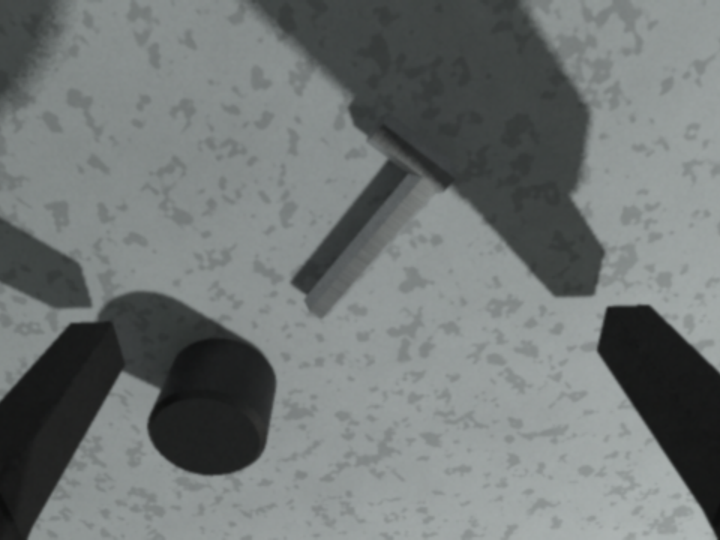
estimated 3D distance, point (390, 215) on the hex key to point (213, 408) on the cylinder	0.057 metres
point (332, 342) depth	0.136 metres
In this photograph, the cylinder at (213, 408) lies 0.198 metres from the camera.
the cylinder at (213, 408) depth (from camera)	0.198 metres
